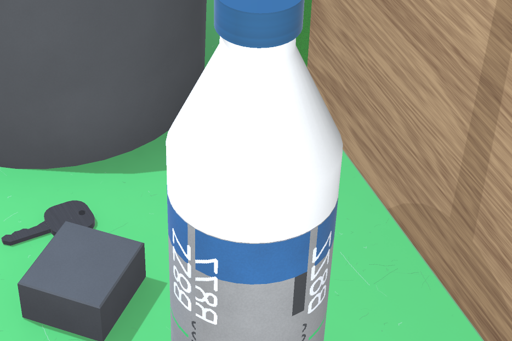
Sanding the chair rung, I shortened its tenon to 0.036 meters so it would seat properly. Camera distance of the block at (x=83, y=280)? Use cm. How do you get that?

Physical span ≈ 5.1 cm
Opposite edges: (32, 264), (132, 295)
Apparent span = √((132 − 32)² + (295 − 264)²) = 105 px
Focal length ≈ 1130 px
Depth = focal length × physical span ÷ apparent span = 1130 × 5.1 ÷ 105 = 54.9 cm
